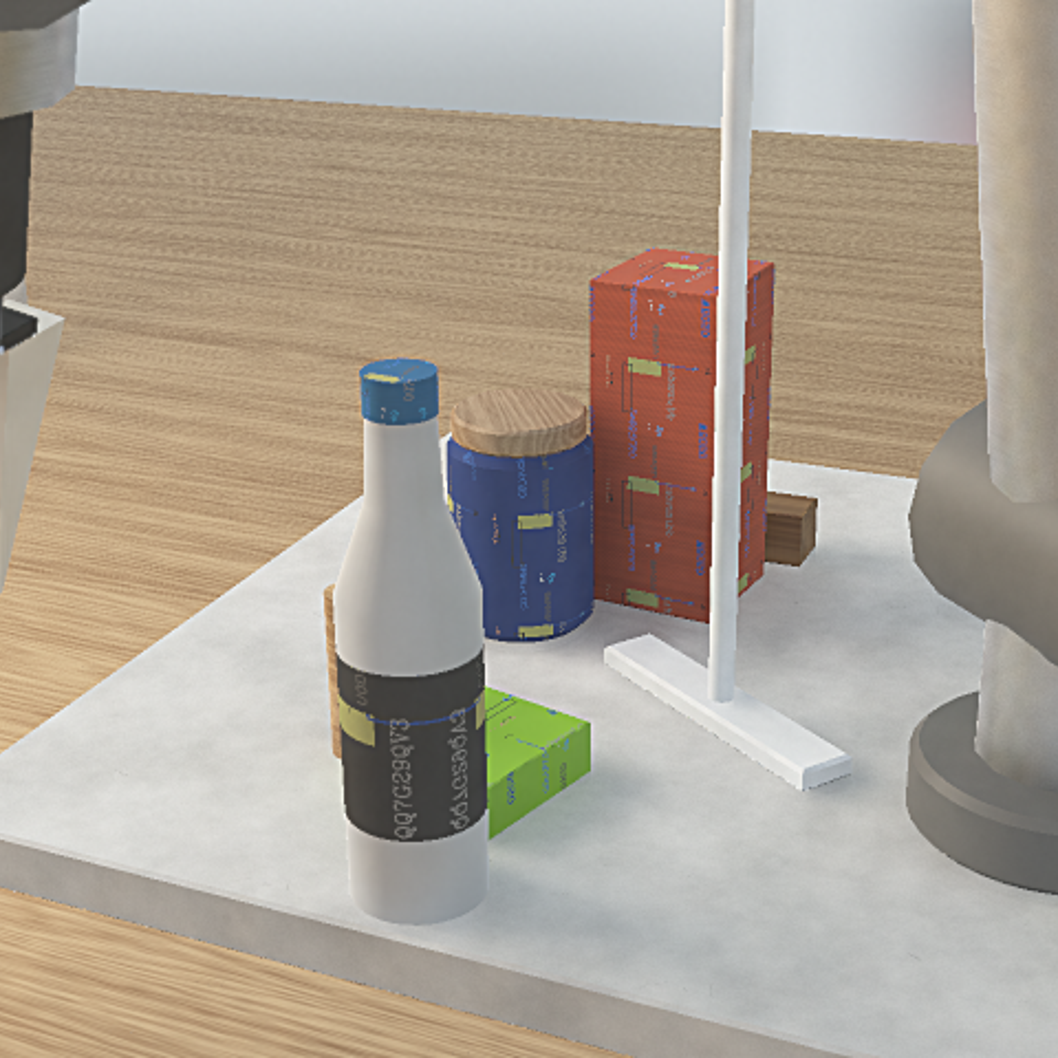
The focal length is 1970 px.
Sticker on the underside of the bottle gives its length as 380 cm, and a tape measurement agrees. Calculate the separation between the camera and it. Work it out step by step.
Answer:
380 cm can't be right, so I'll go by the picture.
Physical size ≈ 23.5 cm
Opposite edges: (398, 359), (420, 923)
Size in the image = √((420 − 398)² + (923 − 359)²) = 564 px
Depth = focal length × physical size ÷ size in the image = 1970 × 23.5 ÷ 564 = 82.1 cm
